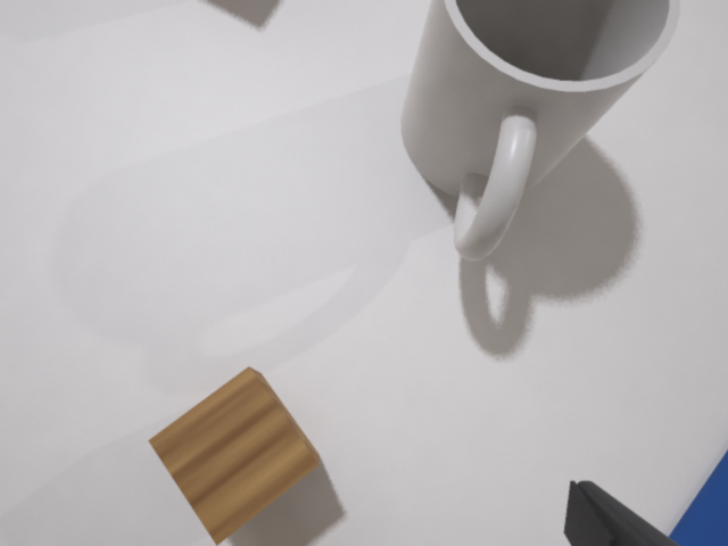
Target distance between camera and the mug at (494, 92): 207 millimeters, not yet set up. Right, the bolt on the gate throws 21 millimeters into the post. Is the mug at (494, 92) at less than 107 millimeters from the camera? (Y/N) N
